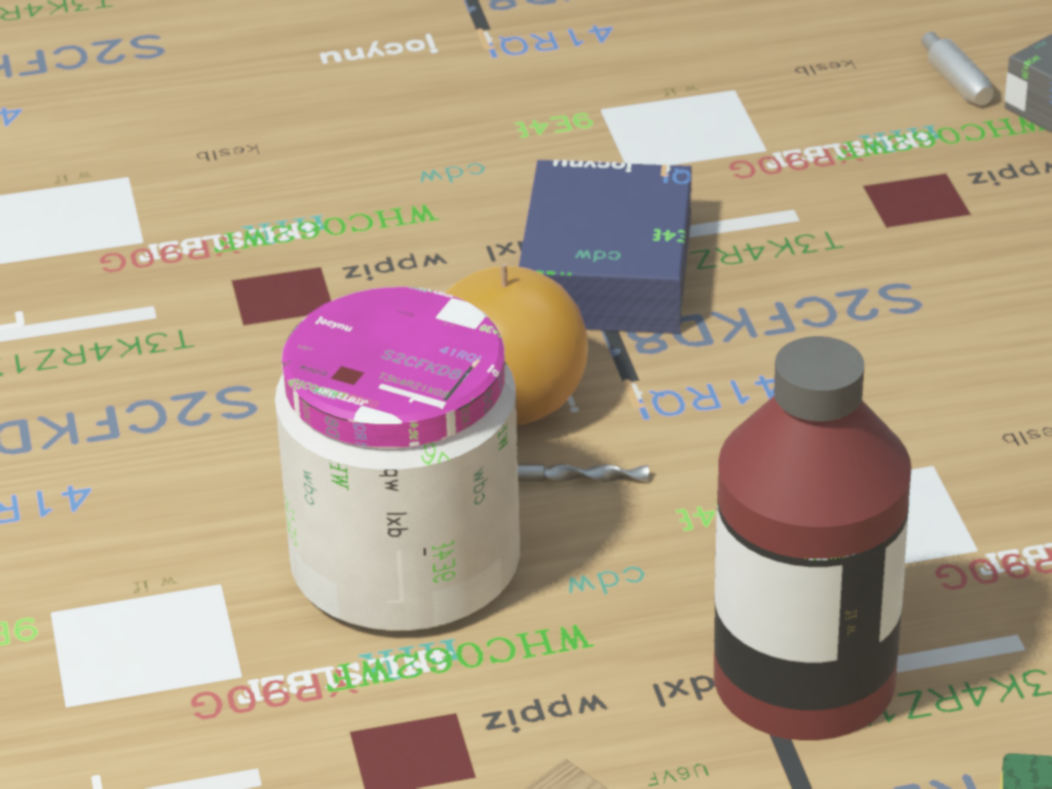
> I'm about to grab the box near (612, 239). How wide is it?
6.9 cm
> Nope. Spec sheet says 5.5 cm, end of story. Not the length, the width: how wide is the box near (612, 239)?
5.5 cm
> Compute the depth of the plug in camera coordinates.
112.5 cm
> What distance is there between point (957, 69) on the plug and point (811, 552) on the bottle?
35.2 cm
